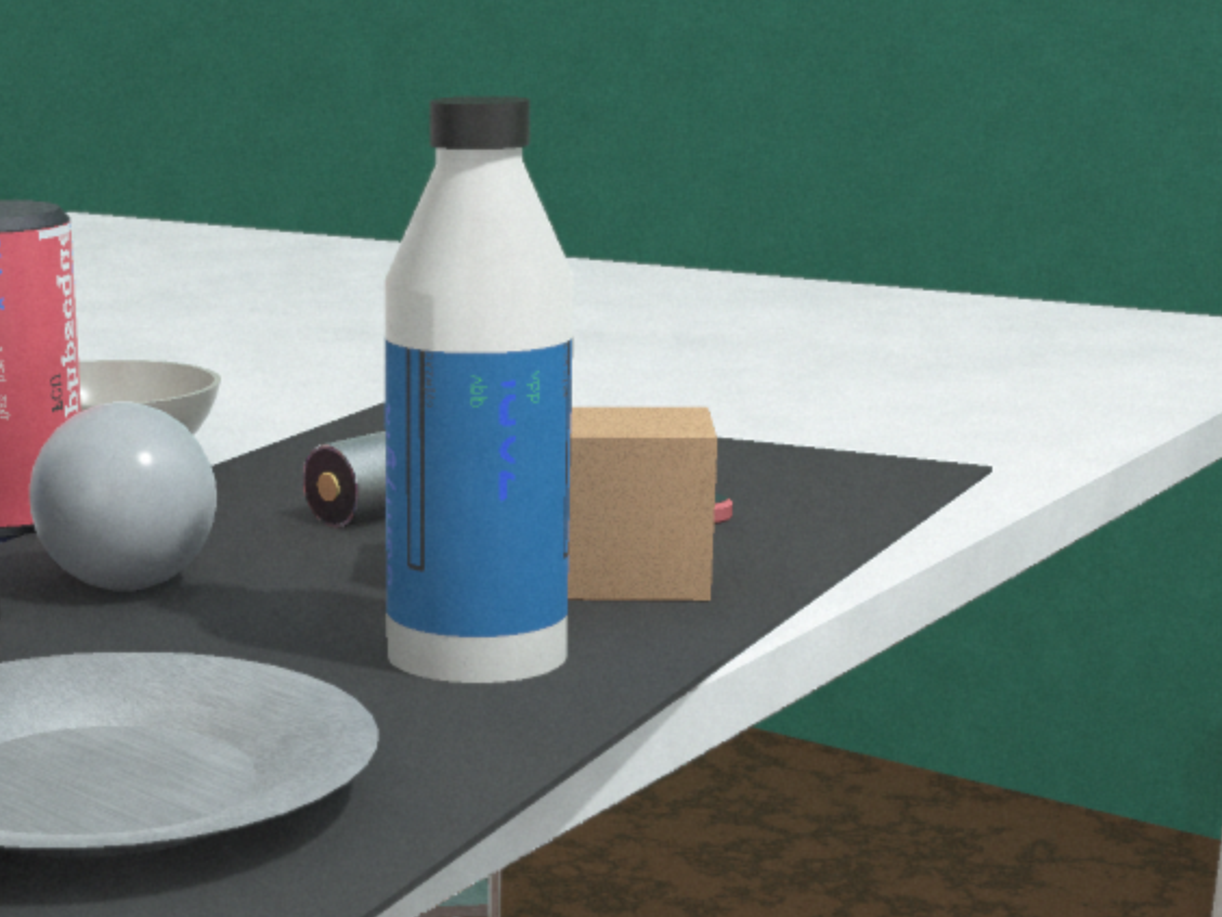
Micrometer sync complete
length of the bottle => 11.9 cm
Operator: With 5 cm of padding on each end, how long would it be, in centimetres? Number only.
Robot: 21.9
